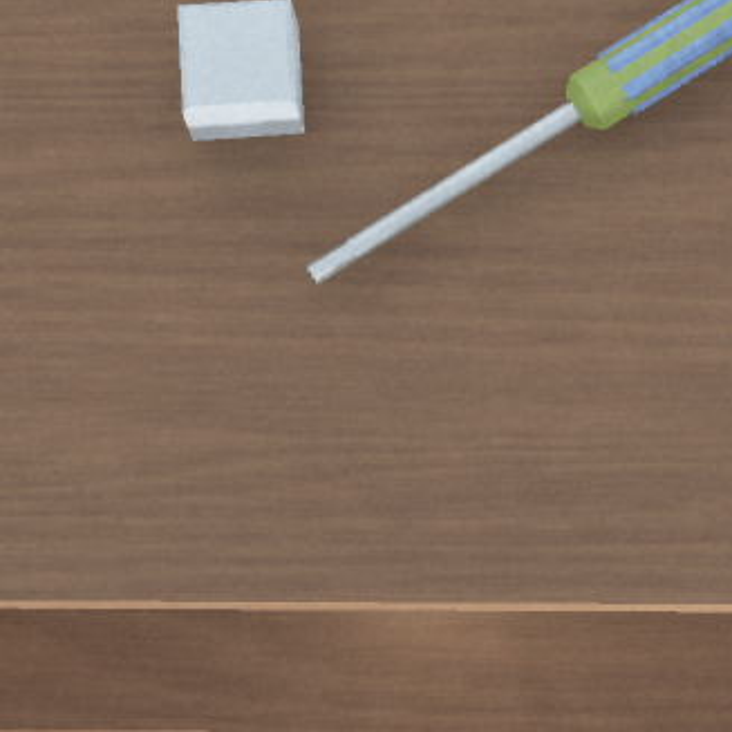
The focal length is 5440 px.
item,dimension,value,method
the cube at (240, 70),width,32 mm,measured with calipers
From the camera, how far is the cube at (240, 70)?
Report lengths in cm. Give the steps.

Actual size ≈ 3.2 cm (given)
Endpoints: (182, 73), (298, 65)
Apparent size = sqrt((298 - 182)^2 + (73 - 65)^2) = 116 px
Depth = focal length * actual size / apparent size = 5440 * 3.2 / 116 = 150.1 cm
